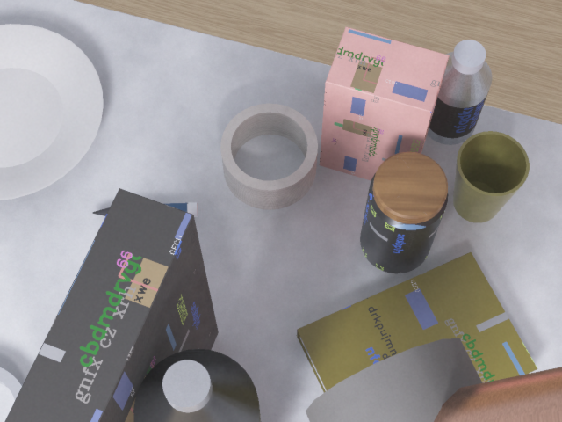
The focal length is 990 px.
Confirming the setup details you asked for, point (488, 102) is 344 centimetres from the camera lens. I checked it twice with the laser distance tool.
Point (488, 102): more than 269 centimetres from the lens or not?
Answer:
yes
